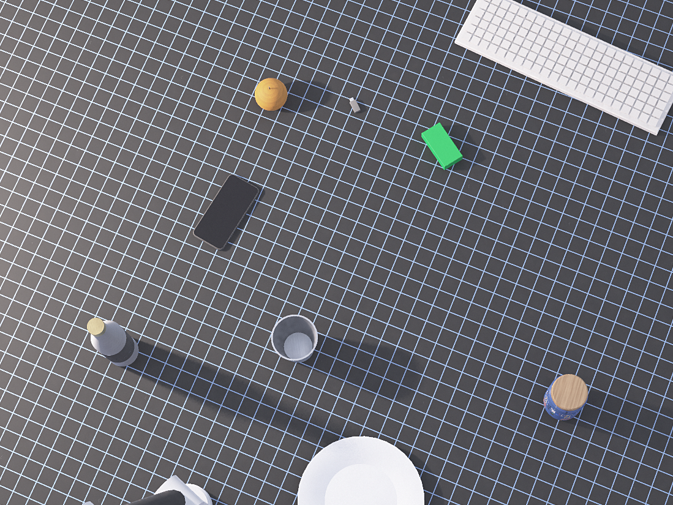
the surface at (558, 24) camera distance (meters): 2.64
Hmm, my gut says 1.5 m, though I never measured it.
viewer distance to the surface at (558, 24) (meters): 2.64
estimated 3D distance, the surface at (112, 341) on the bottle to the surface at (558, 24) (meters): 1.07
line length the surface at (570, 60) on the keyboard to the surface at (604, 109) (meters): 0.12
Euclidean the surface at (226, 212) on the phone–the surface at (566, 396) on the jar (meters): 0.74
